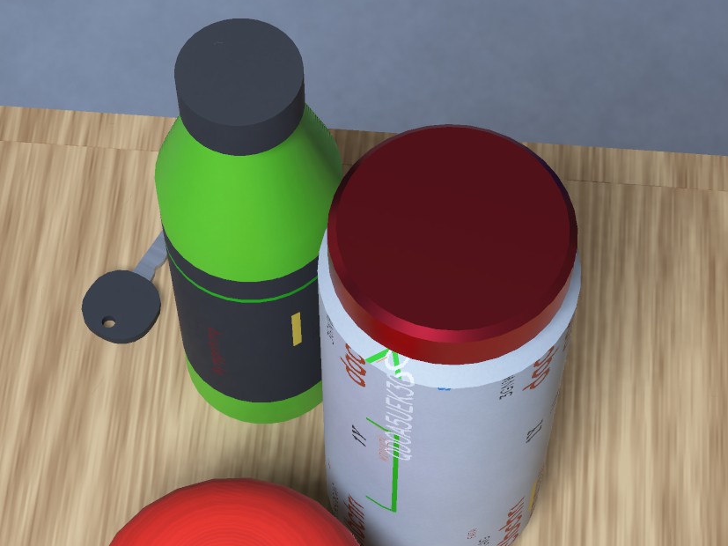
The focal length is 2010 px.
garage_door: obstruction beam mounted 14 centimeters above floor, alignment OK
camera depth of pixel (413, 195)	45 centimeters
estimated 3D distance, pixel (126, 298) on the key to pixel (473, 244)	18 centimeters
